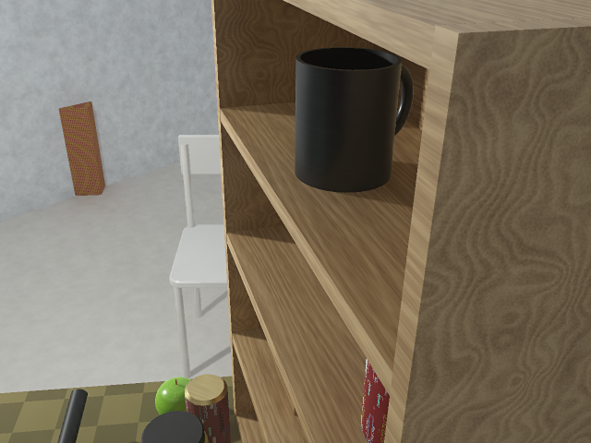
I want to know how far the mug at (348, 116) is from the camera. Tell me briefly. The depth is 0.399 meters.
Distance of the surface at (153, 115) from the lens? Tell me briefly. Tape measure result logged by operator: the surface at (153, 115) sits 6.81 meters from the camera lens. 6.81 meters from the camera.
